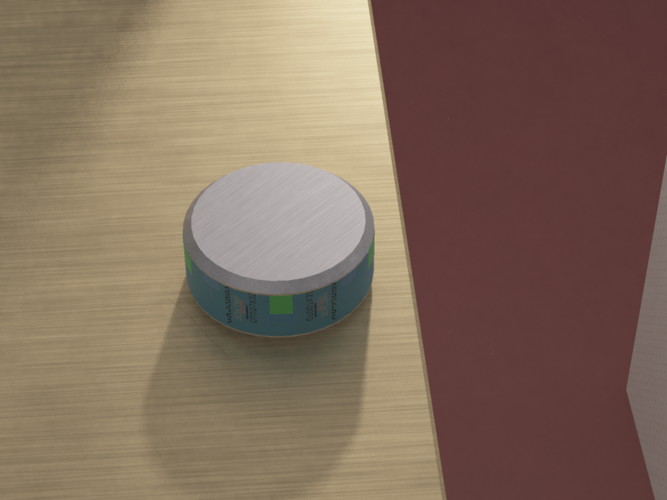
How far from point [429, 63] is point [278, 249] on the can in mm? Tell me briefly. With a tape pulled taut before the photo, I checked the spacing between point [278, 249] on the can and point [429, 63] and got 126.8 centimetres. Between point [278, 249] on the can and point [429, 63], the distance is 1268 mm.
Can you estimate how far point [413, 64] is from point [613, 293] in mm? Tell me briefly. A straight line from point [613, 293] to point [413, 64] would be 393 mm long.
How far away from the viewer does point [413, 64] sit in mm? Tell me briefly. In camera coordinates, point [413, 64] has a depth of 1867 mm.
